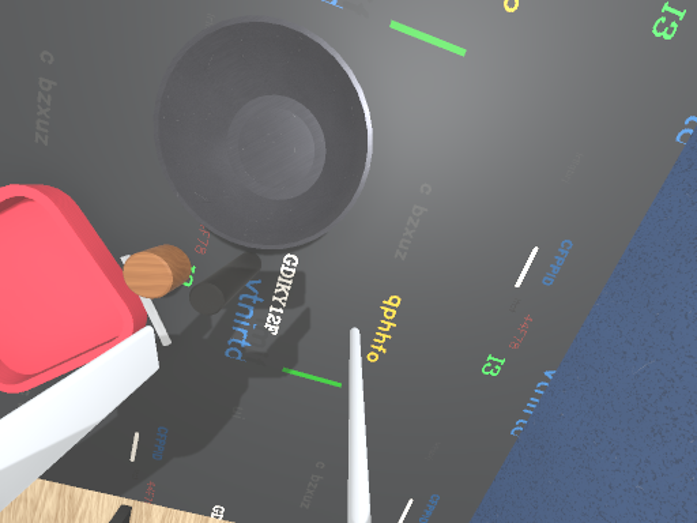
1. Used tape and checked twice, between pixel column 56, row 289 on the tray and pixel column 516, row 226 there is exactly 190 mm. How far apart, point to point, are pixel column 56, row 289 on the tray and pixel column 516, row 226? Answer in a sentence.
It comes to 190 mm.
